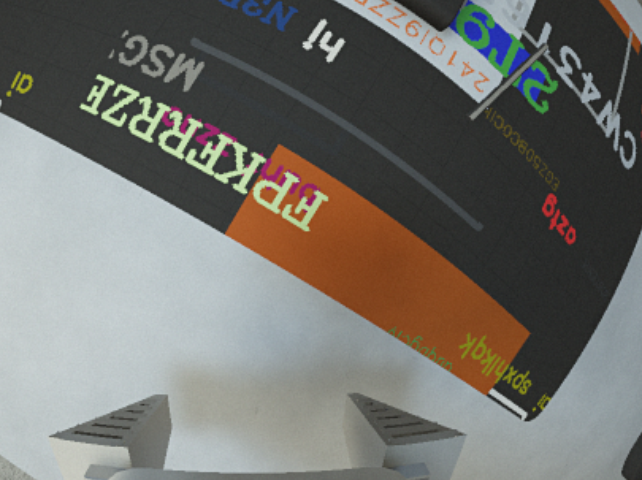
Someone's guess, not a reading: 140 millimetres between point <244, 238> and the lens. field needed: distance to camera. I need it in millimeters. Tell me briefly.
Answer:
Roughly 144 millimetres from the viewpoint.
